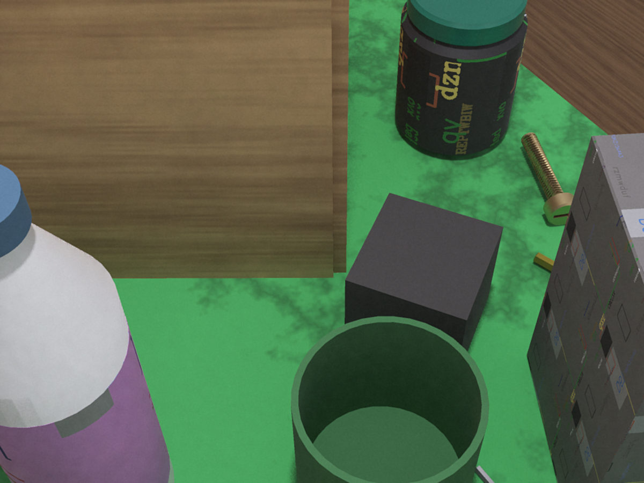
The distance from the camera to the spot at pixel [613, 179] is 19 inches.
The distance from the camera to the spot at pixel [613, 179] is 19 inches.
